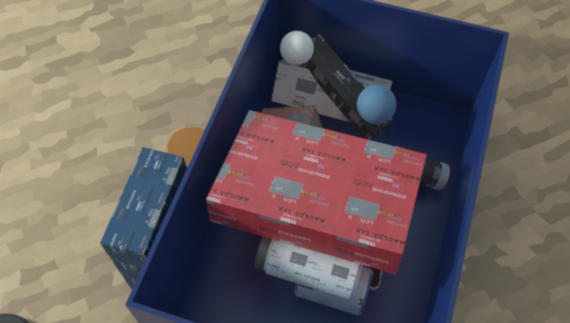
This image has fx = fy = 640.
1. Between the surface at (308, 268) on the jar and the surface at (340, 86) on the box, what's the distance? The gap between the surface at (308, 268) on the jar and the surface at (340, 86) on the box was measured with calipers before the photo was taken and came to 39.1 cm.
39.1 cm
